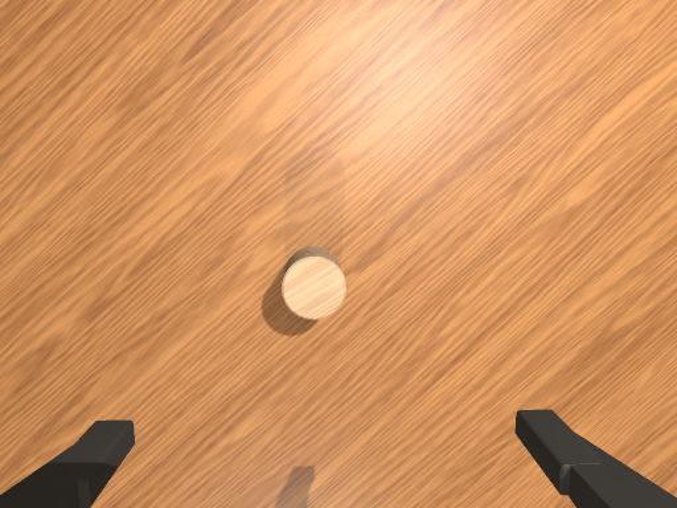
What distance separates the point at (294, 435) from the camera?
34.1 cm
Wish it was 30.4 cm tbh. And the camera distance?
34.1 cm
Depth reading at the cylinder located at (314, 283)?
27.8 cm
